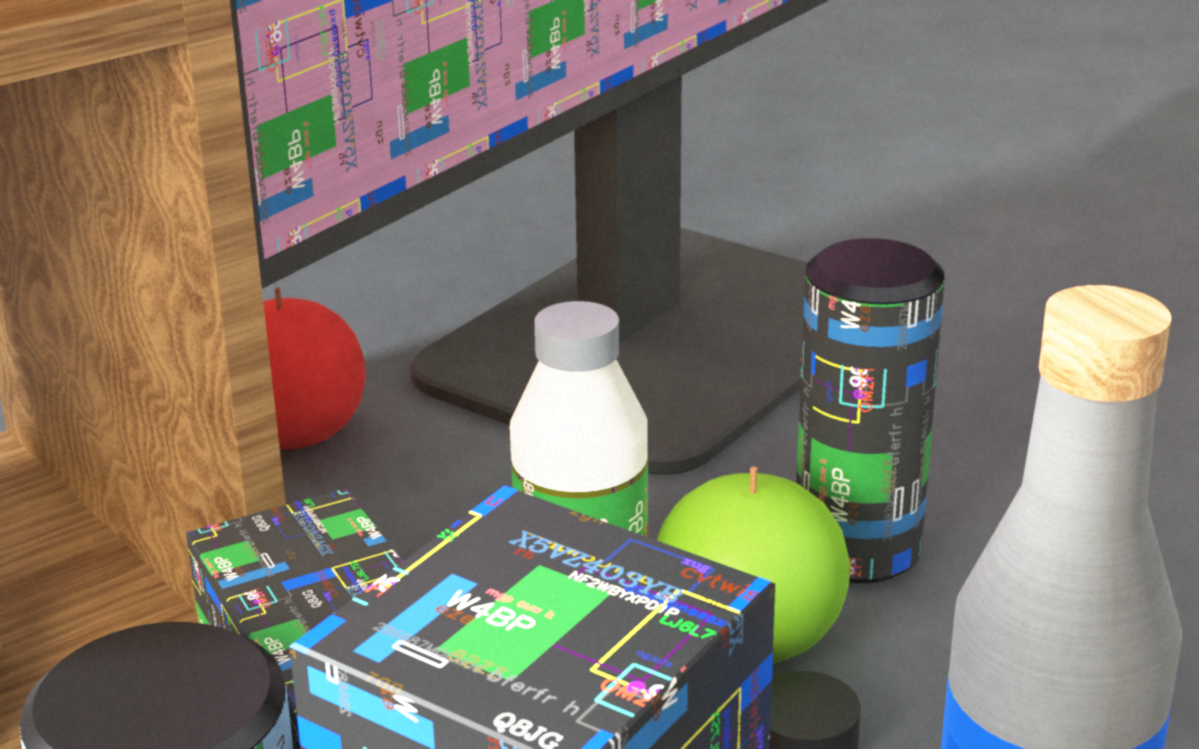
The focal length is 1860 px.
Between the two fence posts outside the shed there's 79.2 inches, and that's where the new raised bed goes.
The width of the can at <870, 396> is 2.1 inches.
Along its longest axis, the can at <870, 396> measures 5.5 inches.
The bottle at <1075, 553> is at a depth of 18.6 inches.
